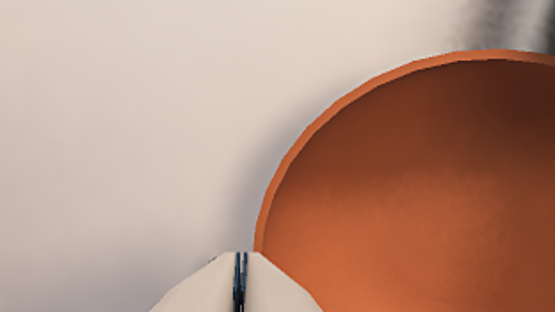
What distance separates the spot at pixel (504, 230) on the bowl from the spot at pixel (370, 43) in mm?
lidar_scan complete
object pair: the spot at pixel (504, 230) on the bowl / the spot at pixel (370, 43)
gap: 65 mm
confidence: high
65 mm, as you mentioned.

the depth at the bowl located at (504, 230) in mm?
It's 199 mm away.

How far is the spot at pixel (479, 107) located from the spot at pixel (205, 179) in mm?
I get 79 mm.

